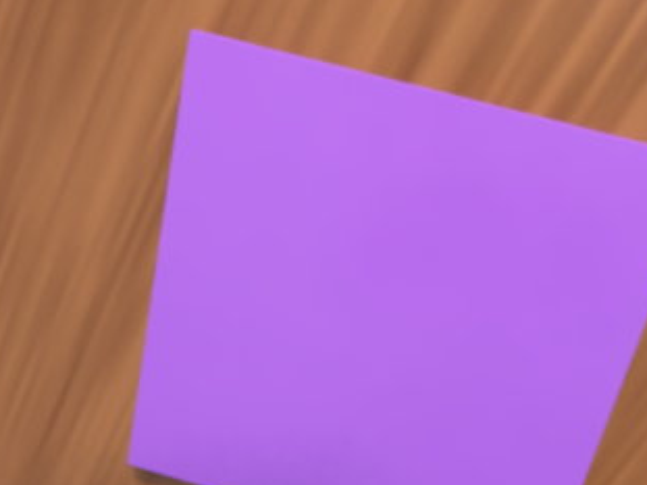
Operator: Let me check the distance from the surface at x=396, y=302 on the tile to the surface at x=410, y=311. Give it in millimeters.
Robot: Roughly 3 millimeters
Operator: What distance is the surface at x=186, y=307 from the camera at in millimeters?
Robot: Roughly 143 millimeters
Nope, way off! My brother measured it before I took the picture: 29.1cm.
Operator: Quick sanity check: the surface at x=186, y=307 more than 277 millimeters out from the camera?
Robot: Yes
